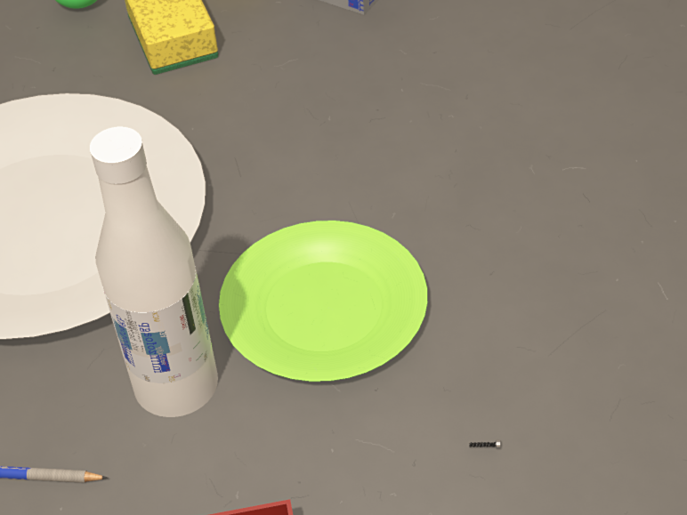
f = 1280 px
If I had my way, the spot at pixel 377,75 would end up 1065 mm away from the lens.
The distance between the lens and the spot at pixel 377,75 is 1120 mm.
